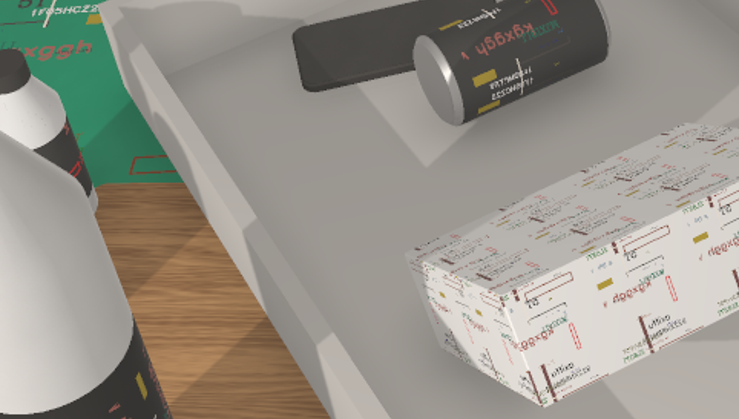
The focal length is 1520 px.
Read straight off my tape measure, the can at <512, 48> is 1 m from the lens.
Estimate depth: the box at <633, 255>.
About 0.756 m
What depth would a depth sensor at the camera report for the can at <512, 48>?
1 m
